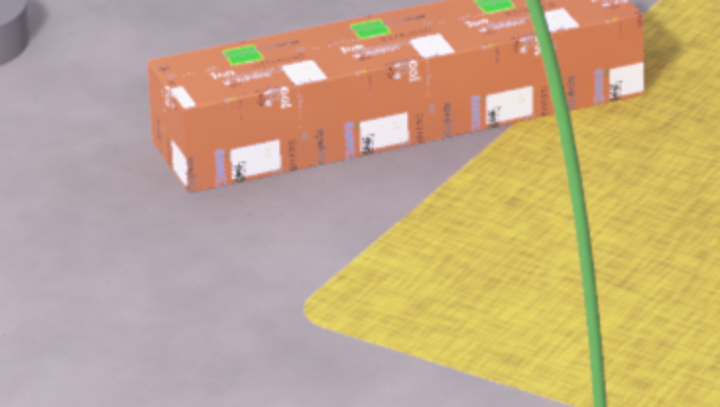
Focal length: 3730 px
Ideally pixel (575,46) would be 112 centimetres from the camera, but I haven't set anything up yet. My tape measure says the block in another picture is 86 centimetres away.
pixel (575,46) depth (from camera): 155 centimetres.
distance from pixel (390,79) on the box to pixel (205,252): 11 centimetres.
